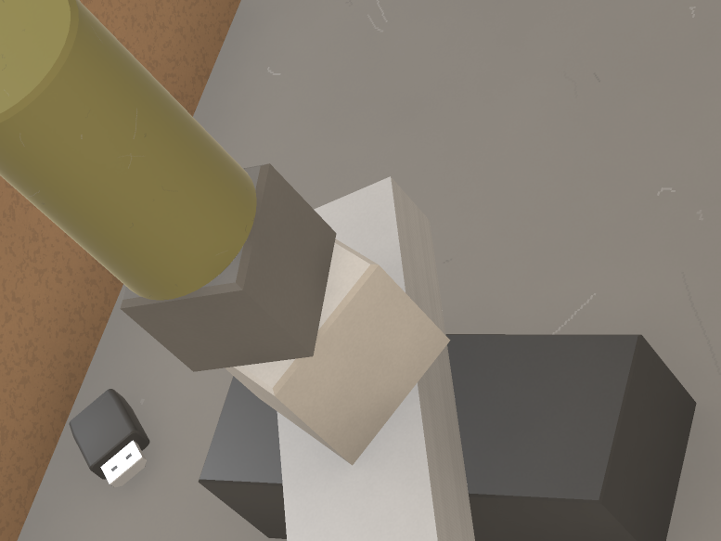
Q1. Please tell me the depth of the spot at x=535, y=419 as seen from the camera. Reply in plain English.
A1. 54.6cm, roughly.

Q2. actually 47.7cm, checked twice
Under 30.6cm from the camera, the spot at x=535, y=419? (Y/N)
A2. N

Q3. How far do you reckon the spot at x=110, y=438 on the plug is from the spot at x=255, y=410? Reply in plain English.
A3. 7.6cm

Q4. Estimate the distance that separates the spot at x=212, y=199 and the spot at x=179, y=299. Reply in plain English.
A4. Straight line: 2.6cm.

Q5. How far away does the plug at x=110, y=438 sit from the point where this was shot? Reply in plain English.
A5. That's 58.2cm.

